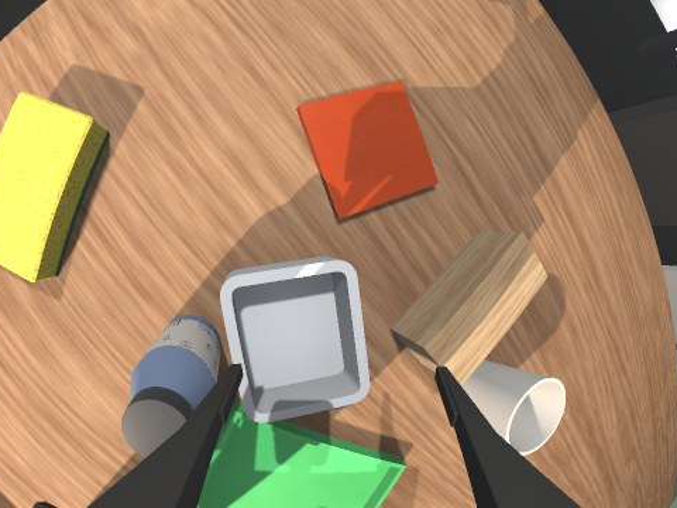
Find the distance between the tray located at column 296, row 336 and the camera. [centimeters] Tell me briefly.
25.3 centimeters, roughly.
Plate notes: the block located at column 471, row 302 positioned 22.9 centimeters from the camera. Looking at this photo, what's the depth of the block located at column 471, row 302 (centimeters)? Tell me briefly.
22.9 centimeters, as you mentioned.
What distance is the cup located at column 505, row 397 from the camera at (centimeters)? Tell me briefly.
Depth: 22.8 centimeters.
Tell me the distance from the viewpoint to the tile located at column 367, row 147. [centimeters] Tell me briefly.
25.5 centimeters.
